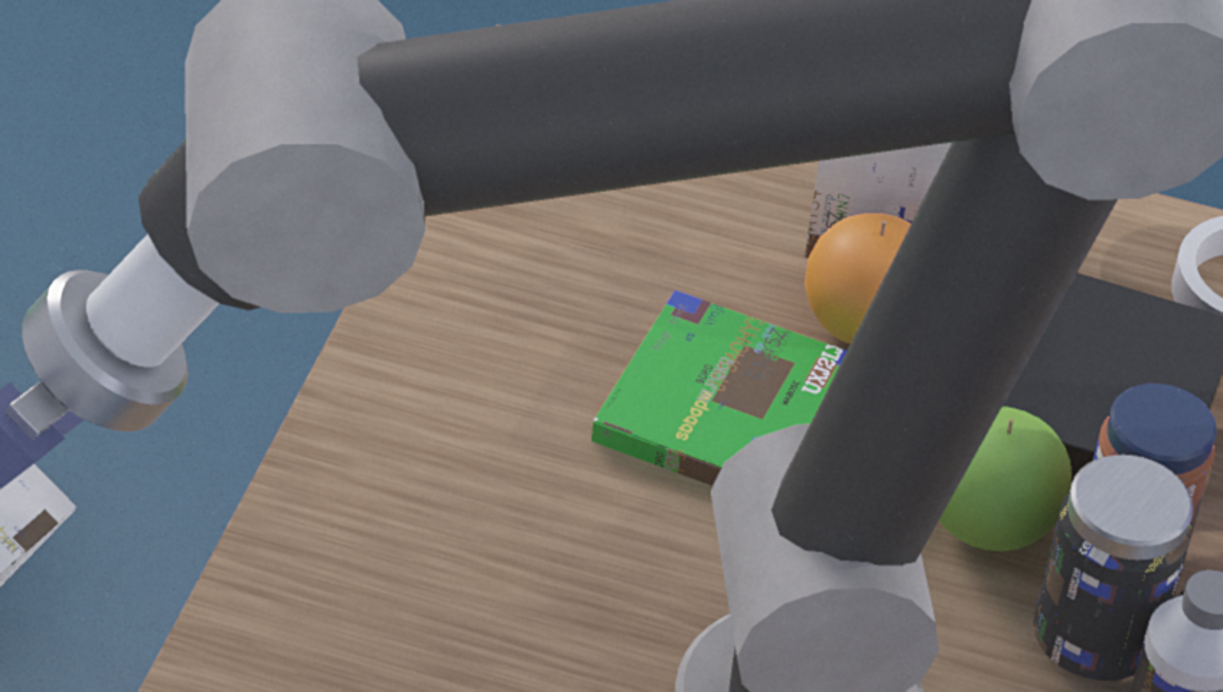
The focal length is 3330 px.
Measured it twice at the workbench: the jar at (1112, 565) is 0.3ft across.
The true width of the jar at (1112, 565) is 0.3ft.
